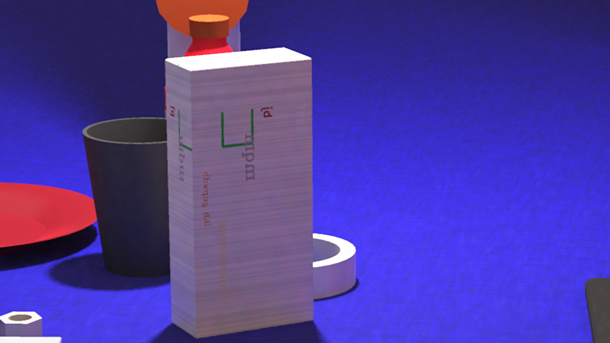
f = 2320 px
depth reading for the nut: 1.56 meters
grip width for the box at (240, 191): 0.1 meters
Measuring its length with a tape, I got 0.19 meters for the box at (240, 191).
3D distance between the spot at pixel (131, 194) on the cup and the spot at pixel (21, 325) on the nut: 0.17 meters
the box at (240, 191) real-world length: 0.19 meters
